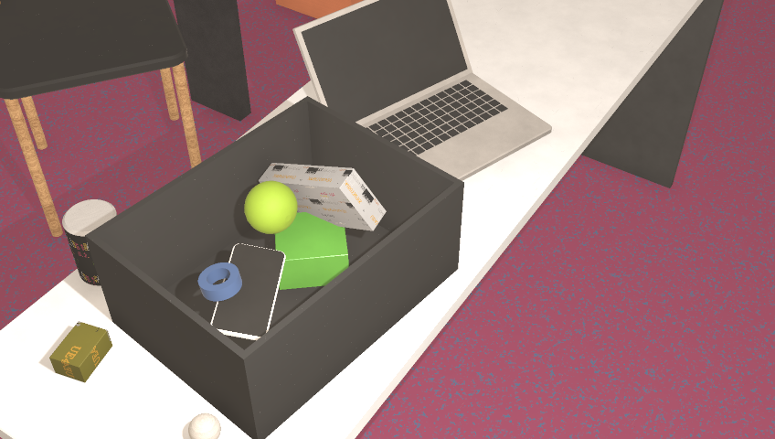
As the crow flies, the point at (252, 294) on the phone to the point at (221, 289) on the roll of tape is 51 millimetres.
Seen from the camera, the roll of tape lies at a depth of 1194 millimetres.
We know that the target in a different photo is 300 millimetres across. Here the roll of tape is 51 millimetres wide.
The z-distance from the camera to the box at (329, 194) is 1195 millimetres.
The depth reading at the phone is 1159 millimetres.
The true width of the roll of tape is 51 millimetres.
